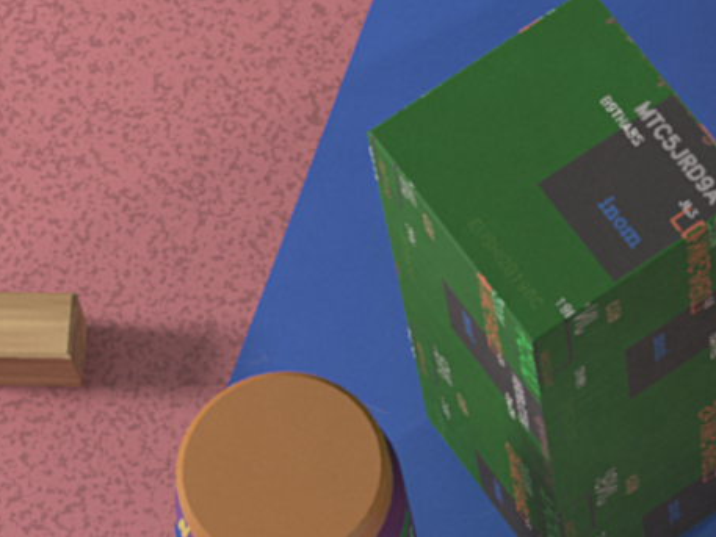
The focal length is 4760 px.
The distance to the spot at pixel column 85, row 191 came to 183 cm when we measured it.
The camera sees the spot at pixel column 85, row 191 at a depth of 183 cm.
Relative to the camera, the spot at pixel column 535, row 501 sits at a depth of 168 cm.
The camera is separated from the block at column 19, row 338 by 177 cm.
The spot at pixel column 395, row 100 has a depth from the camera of 183 cm.
